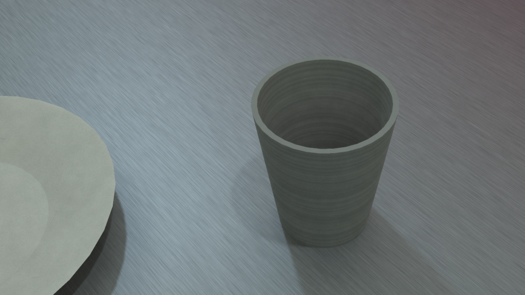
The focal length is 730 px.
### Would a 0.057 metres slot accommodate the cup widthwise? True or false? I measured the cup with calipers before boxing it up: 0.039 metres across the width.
true

